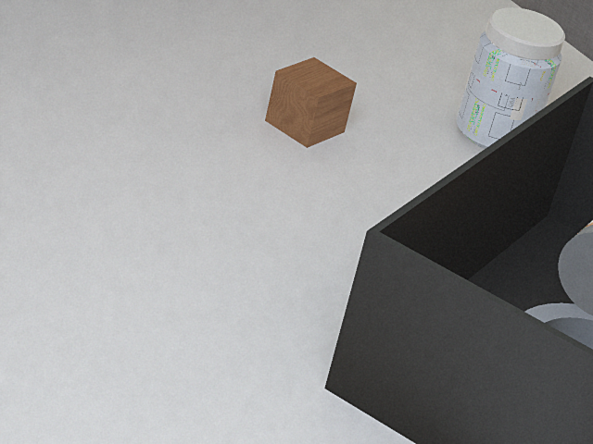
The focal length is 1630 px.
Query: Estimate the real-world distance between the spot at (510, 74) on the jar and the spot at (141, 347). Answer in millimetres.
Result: About 403 mm
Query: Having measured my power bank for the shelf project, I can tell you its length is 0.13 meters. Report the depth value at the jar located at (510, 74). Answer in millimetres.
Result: About 1246 mm
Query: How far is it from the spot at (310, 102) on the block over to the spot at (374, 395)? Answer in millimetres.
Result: About 310 mm
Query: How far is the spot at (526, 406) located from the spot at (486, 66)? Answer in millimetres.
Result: About 404 mm
